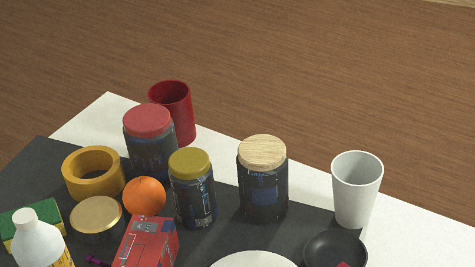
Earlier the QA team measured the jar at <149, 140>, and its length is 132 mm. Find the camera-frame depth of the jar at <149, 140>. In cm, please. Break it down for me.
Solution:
True span ≈ 13.2 cm (as stated)
Edge pixels: (143, 103), (159, 181)
Span in the image = sqrt((159 - 143)^2 + (181 - 103)^2) = 80 px
Focal length ≈ 610 px
Depth = focal length * true span / span in the image = 610 * 13.2 / 80 = 100.7 cm
